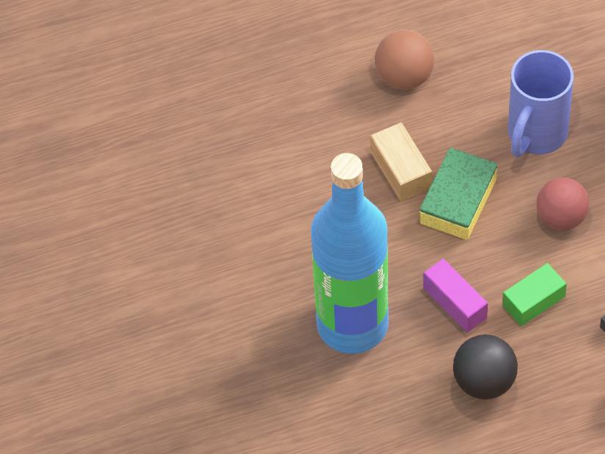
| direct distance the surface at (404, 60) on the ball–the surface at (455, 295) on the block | 29 cm |
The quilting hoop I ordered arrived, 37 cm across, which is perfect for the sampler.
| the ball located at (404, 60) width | 7 cm |
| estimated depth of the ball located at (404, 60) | 274 cm |
